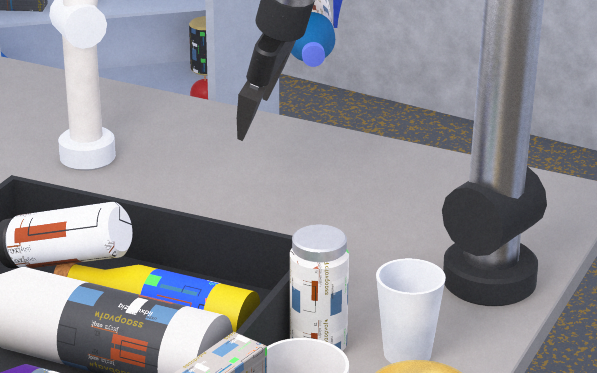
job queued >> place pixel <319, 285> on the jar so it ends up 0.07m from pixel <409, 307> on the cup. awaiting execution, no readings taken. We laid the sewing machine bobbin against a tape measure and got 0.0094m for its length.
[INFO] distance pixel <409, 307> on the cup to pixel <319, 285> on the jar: 0.09m
